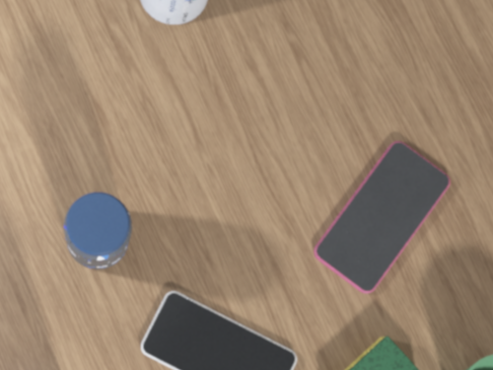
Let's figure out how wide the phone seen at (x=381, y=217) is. Something like 7.5 centimeters.
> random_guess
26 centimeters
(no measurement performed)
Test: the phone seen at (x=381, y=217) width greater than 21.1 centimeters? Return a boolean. false
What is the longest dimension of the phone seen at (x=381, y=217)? Roughly 15.7 centimeters.
